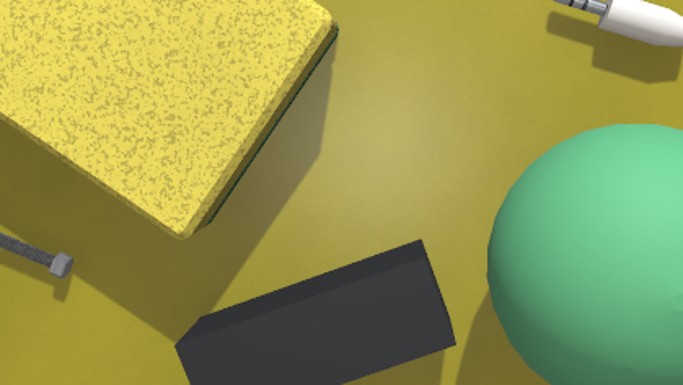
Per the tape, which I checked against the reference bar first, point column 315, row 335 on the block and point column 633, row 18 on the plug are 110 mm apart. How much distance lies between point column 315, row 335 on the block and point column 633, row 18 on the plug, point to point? Straight line: 110 mm.
